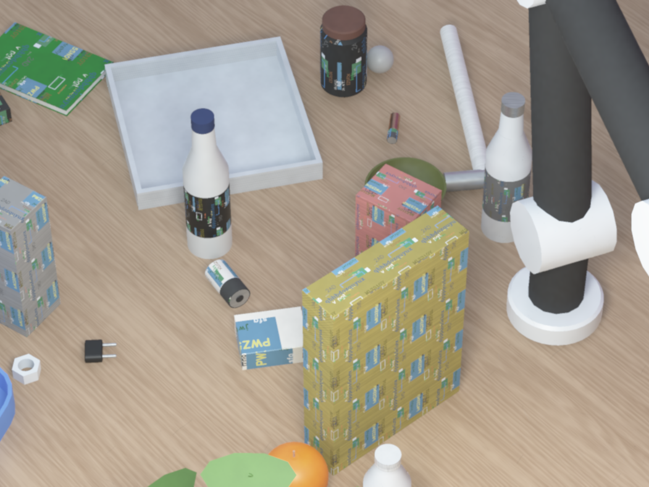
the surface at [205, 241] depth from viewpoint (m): 2.93
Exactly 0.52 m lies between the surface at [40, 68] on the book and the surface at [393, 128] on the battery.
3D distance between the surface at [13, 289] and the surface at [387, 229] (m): 0.48
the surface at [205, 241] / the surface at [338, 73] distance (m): 0.36
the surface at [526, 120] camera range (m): 3.13
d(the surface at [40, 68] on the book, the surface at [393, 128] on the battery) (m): 0.52
